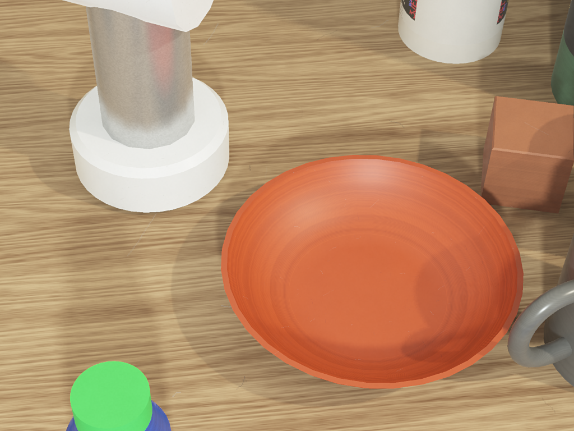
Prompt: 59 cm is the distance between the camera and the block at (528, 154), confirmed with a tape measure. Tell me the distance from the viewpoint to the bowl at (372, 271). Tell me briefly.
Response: The camera is 58.4 cm from the bowl at (372, 271).

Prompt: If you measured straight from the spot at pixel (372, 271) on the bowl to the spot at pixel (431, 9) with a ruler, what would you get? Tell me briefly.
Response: Straight line: 19.1 cm.

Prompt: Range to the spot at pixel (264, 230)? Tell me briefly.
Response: That's 58.4 cm.

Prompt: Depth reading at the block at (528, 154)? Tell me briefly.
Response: The camera is 59 cm from the block at (528, 154).

